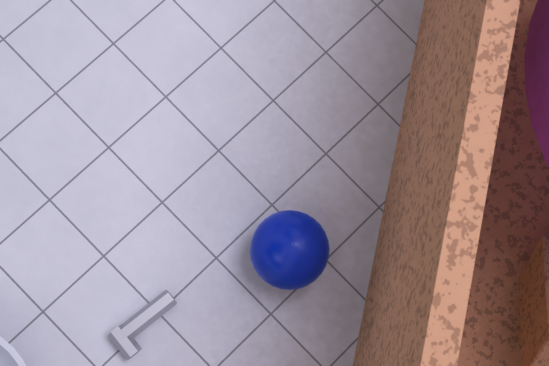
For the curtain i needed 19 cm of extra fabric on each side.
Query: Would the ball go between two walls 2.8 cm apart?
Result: nope
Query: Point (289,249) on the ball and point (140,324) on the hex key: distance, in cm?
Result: 8.5 cm
